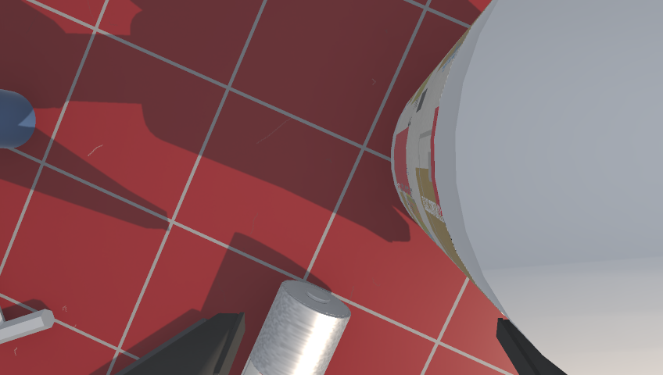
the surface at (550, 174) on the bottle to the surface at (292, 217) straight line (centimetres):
13.3
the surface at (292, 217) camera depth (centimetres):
17.4
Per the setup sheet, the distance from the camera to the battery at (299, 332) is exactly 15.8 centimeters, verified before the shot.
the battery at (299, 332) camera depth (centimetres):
15.8
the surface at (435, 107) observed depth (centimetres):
8.1
